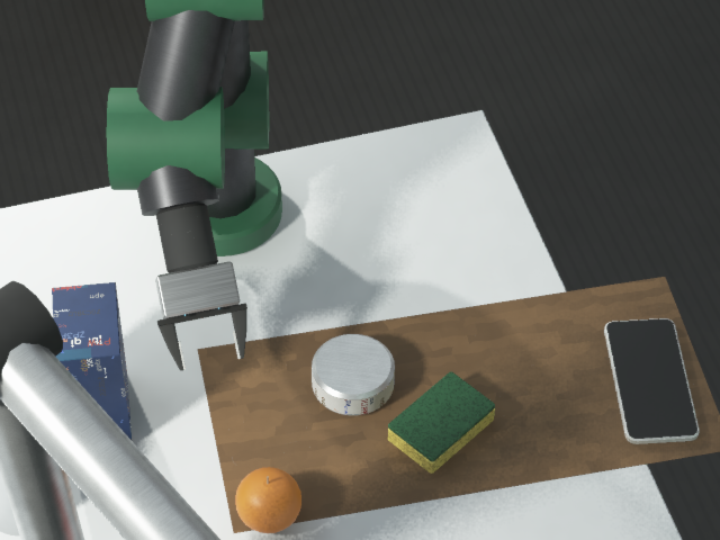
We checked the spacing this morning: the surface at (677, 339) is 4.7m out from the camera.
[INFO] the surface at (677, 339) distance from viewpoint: 4.7m.
